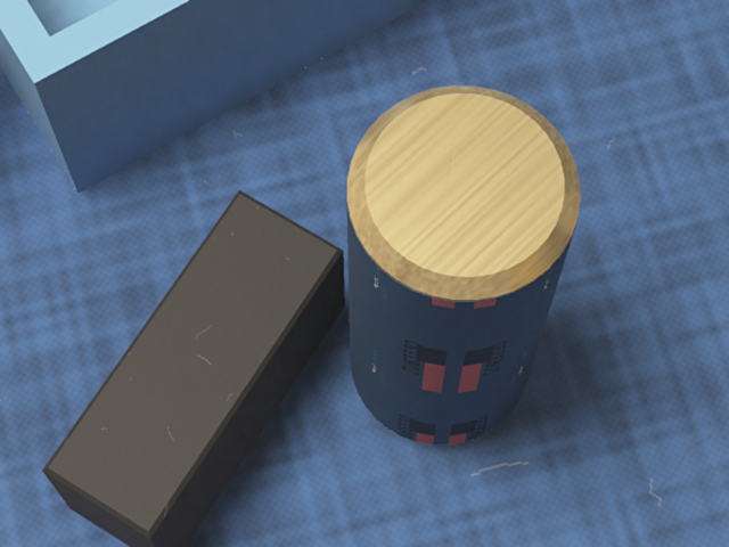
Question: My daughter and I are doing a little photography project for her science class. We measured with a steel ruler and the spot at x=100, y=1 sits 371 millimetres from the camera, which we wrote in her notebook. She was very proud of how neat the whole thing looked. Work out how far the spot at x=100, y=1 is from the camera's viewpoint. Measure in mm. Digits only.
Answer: 371

